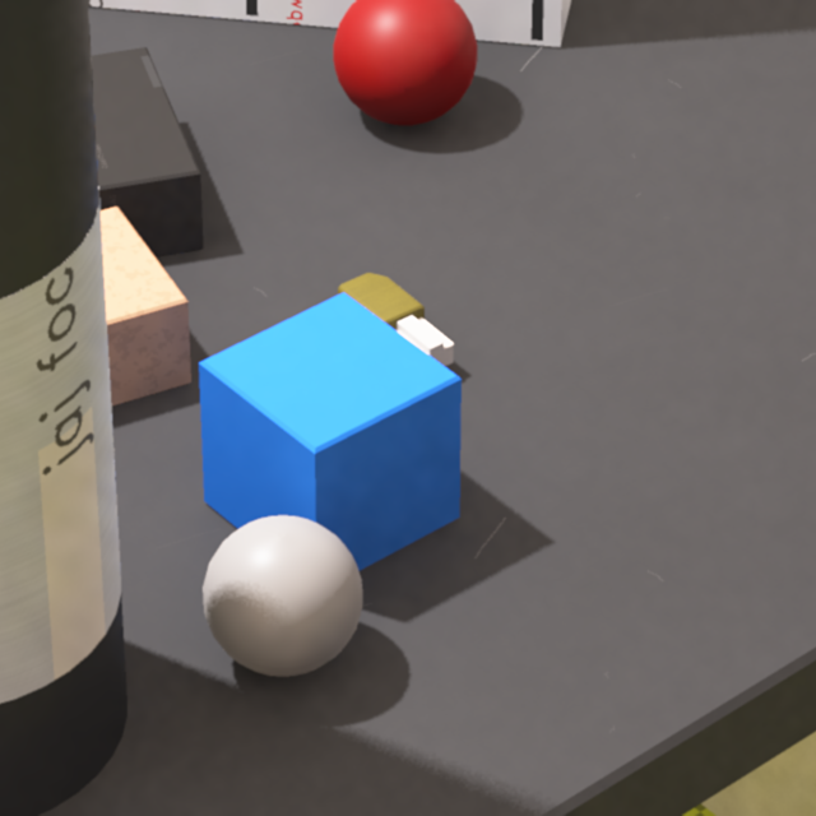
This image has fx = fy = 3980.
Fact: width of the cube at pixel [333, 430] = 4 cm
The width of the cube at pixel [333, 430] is 4 cm.
